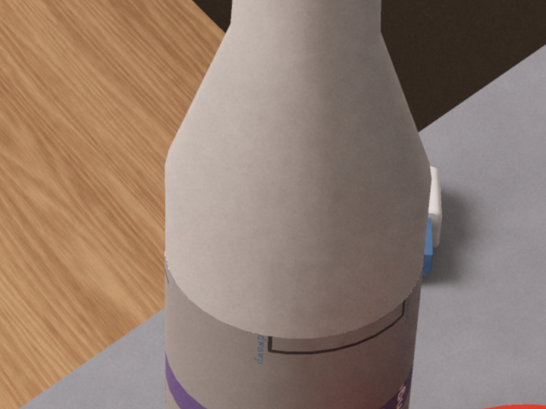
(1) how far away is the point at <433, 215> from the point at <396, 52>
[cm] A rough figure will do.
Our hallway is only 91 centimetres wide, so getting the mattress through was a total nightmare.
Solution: I get 116 centimetres.
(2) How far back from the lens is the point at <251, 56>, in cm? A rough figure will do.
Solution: The camera is 46 centimetres from the point at <251, 56>.
